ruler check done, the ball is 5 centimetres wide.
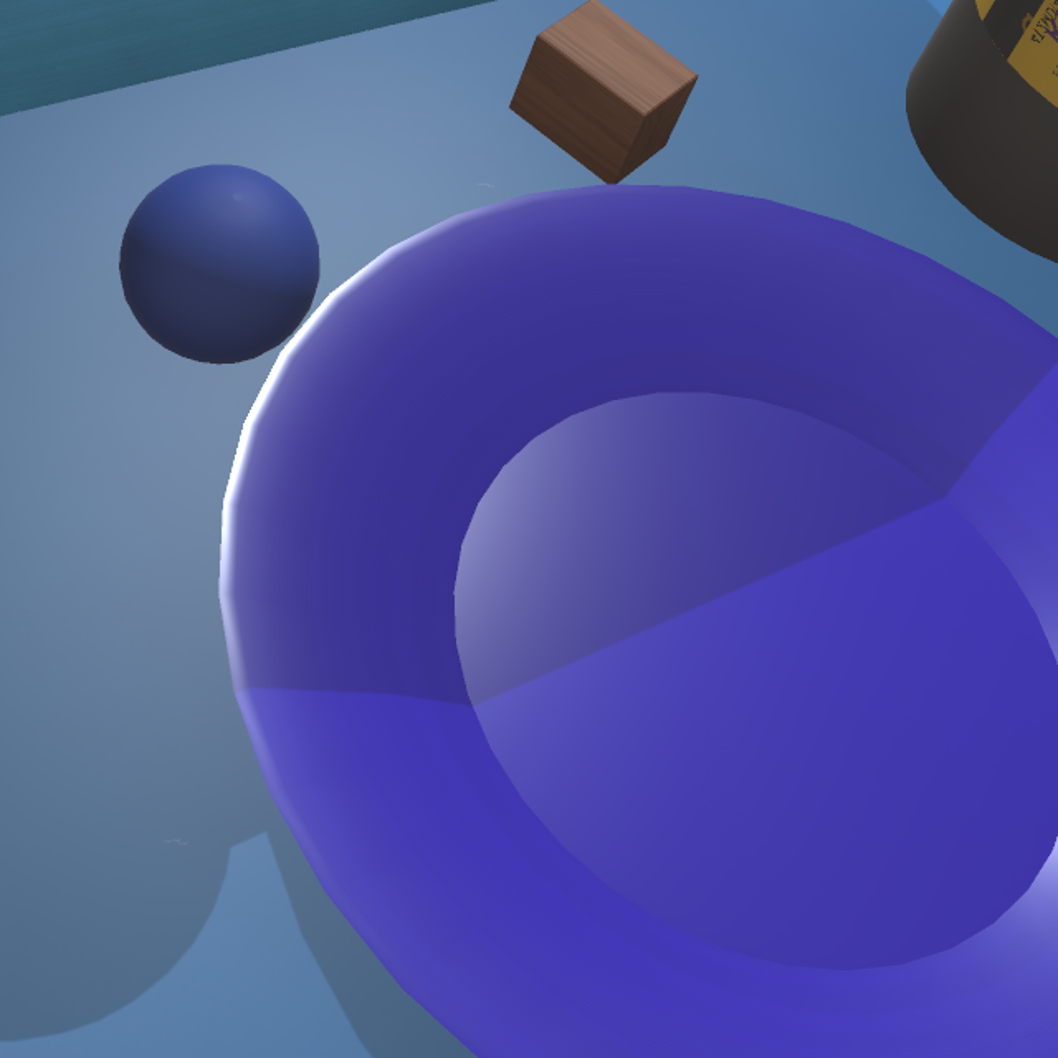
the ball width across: 5 centimetres
